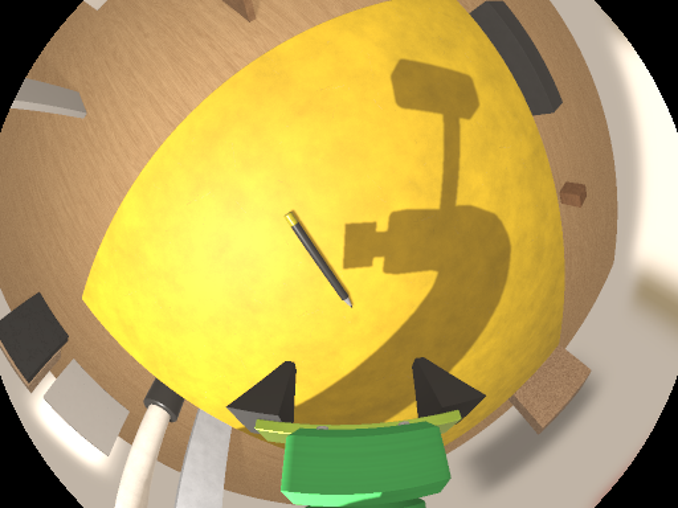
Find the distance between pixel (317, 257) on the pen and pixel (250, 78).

233 mm or so.

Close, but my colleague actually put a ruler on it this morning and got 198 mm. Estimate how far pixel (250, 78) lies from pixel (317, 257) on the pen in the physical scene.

198 mm

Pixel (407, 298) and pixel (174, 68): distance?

I get 1175 mm.

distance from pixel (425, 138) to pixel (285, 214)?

I get 171 mm.

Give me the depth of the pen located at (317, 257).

Depth: 220 mm.

